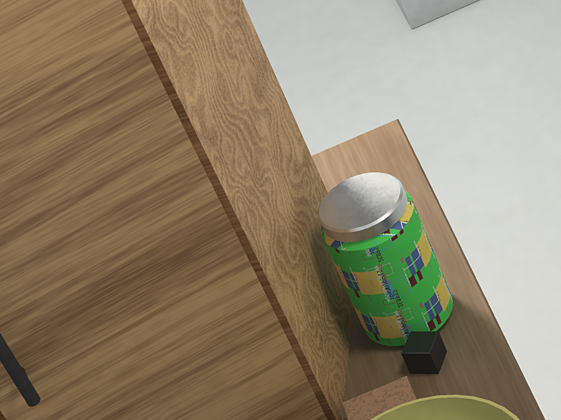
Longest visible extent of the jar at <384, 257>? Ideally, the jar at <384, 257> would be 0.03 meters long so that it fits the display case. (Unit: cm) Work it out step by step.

Depth ≈ 154.8 cm
Endpoints: (349, 178), (417, 330)
Apparent size = √((417 - 349)² + (330 - 178)²) = 167 px
Focal length ≈ 1770 px
Actual size = depth · apparent size / focal length = 154.8 · 167 / 1770 = 14.6 cm
